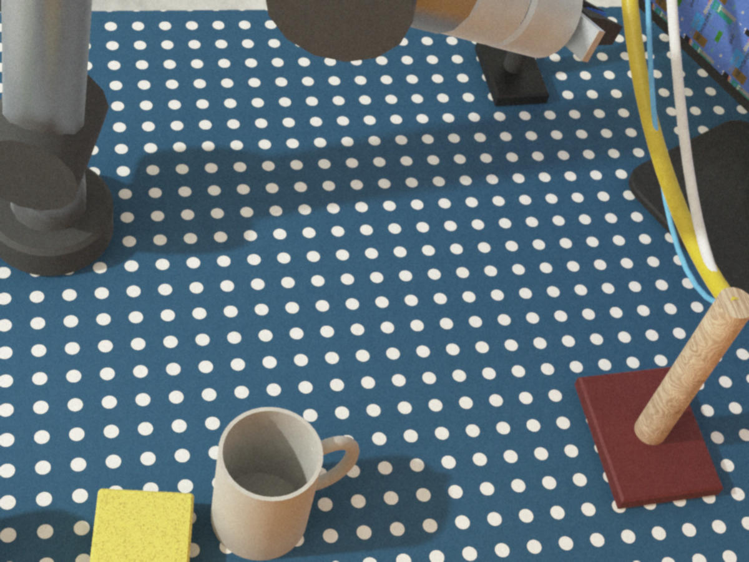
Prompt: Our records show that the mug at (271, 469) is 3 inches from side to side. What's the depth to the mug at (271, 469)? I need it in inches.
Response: It's 35.8 inches away.

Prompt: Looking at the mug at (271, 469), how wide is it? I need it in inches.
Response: It's 3 inches.

